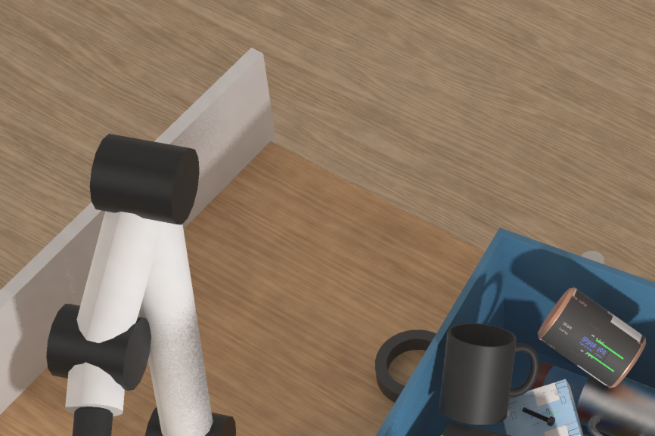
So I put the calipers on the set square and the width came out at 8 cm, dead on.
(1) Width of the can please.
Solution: 7 cm
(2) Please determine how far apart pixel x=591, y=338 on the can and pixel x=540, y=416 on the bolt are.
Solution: 11 cm
